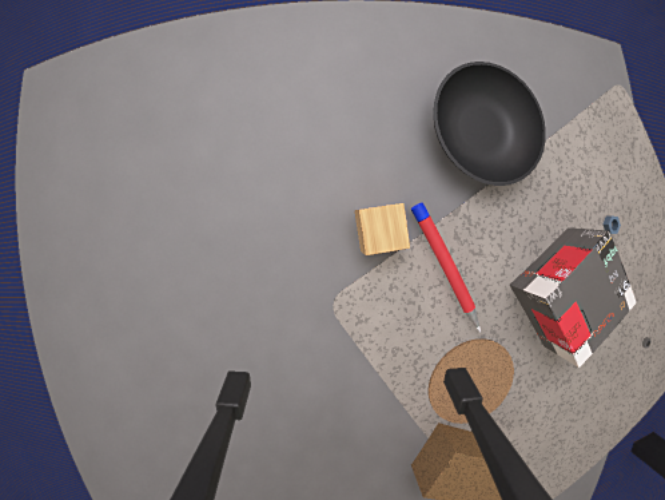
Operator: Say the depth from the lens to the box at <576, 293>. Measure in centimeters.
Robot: 25.1 cm
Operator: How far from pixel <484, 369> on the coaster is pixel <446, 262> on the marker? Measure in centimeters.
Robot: 12.1 cm
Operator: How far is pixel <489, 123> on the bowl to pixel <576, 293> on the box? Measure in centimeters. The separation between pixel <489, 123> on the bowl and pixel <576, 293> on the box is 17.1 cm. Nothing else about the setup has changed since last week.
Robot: 17.1 cm
